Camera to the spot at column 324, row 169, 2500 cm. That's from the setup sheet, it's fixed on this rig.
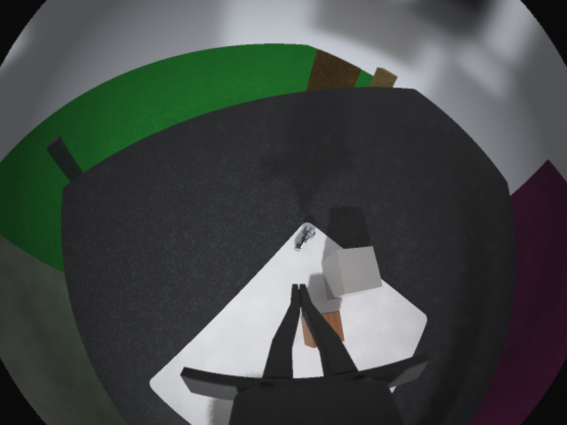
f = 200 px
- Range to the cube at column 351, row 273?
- 17.5 cm
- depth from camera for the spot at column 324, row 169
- I think there's been a mix-up: it looks like 30.6 cm, not 2500 cm.
